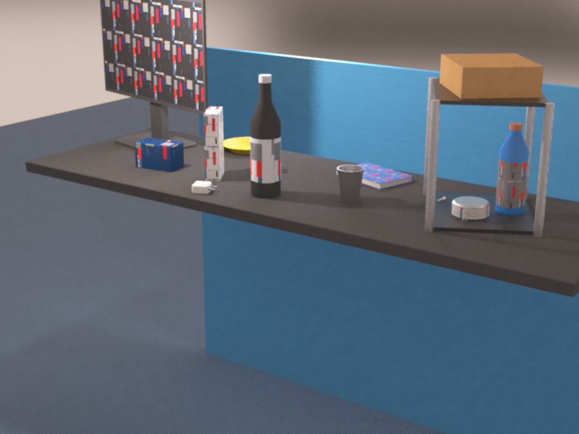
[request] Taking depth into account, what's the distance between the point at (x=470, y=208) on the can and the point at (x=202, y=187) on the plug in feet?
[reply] ~2.2 feet
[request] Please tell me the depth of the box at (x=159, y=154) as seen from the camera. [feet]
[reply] About 8.3 feet.
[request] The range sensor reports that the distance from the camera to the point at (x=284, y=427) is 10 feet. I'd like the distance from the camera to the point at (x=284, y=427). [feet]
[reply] It's 10 feet.
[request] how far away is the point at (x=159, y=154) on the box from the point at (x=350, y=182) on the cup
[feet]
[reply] 1.9 feet
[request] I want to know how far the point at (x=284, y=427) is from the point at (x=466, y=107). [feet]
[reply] It comes to 3.9 feet.
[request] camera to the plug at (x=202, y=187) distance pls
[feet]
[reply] It's 7.7 feet away.
